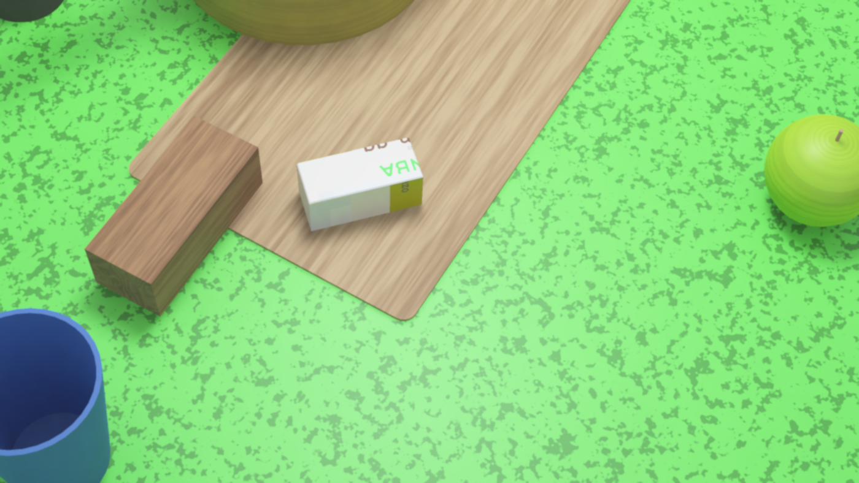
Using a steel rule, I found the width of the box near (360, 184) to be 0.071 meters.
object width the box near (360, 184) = 0.071 meters
